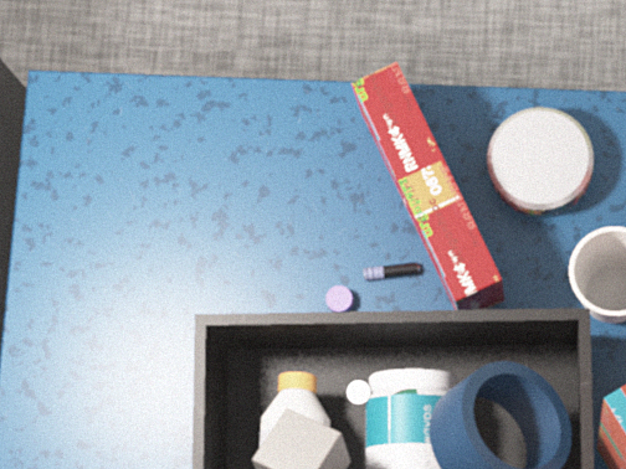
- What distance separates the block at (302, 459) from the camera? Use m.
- 1.62 meters
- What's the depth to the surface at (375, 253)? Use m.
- 1.79 meters
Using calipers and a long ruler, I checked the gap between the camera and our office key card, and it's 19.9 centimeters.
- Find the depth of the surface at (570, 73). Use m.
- 2.76 meters
